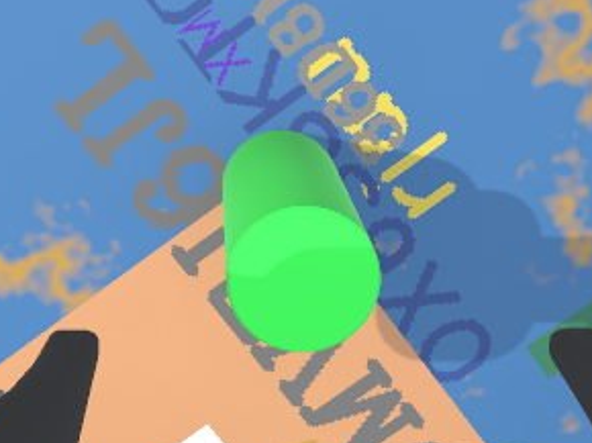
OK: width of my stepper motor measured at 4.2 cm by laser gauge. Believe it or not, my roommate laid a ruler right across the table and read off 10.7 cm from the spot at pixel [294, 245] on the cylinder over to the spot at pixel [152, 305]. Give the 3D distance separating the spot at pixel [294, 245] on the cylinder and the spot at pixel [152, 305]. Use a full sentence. Between the spot at pixel [294, 245] on the cylinder and the spot at pixel [152, 305], the distance is 10.7 cm.
